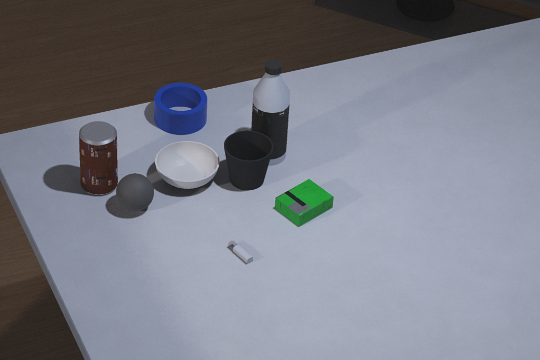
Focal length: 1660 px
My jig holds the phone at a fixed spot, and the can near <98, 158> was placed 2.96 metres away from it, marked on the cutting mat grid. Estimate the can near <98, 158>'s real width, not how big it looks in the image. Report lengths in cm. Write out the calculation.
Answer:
Depth = 296.0 cm (given)
Opposite edges: (79, 158), (116, 157)
Size in pixels = sqrt((116 - 79)^2 + (158 - 157)^2) = 37 px
Physical size = depth * size in pixels / focal length = 296.0 * 37 / 1660 = 6.6 cm
